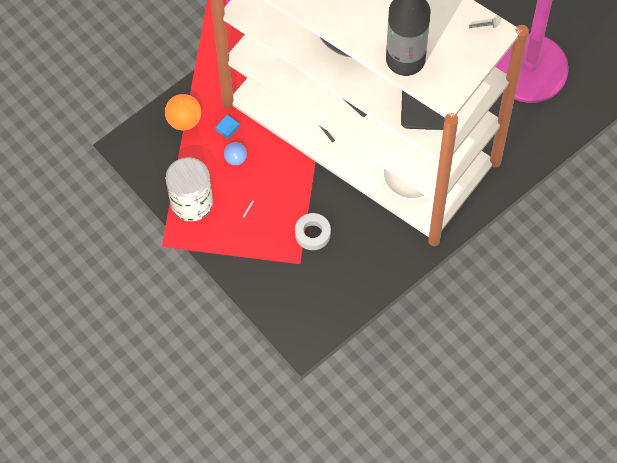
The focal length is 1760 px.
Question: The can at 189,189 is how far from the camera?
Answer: ~296 cm

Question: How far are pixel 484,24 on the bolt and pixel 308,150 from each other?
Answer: ~53 cm

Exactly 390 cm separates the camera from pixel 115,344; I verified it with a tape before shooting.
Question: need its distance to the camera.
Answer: 390 cm

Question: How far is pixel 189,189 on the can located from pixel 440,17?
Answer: ~55 cm

